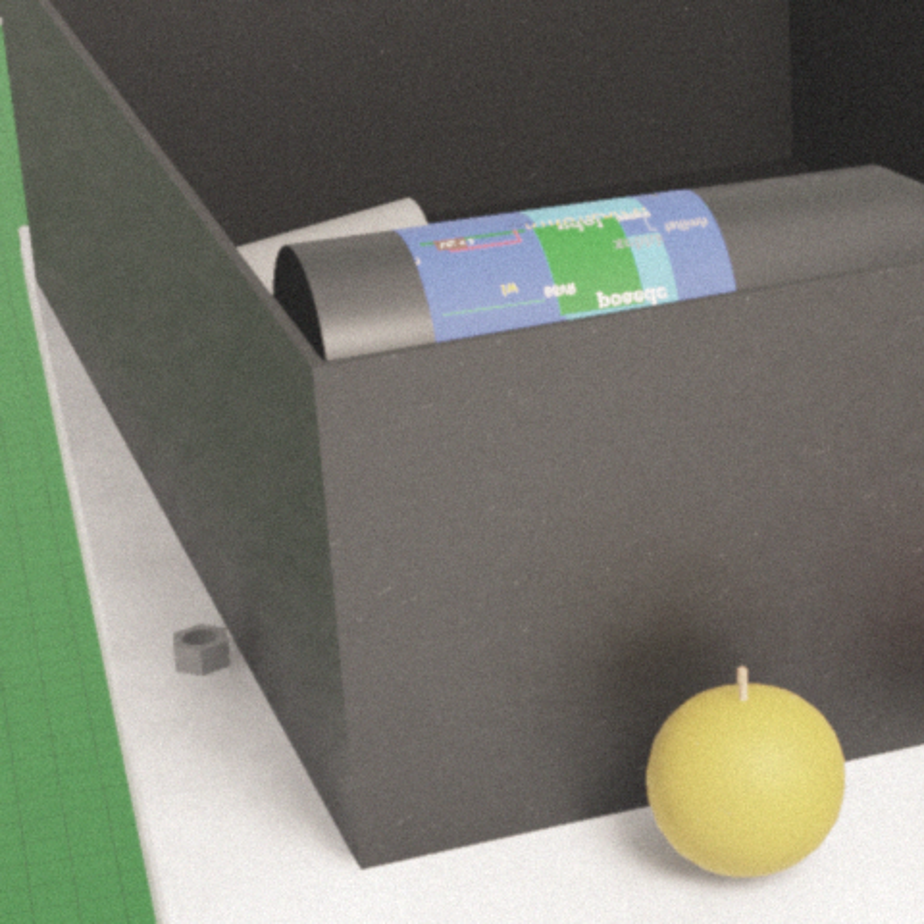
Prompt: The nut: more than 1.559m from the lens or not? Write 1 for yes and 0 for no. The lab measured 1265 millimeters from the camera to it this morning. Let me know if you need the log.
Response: 0.

